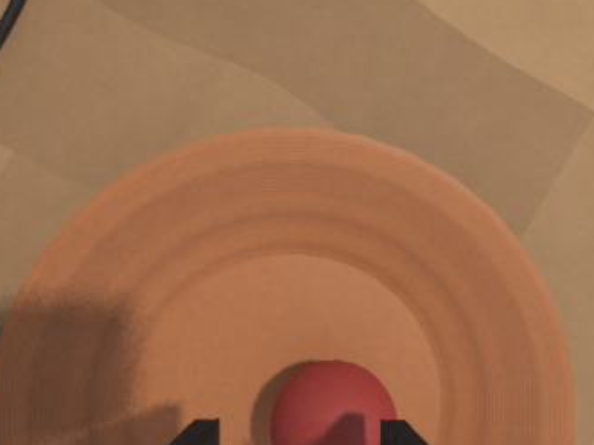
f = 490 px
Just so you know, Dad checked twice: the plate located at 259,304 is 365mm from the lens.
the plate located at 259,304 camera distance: 365mm
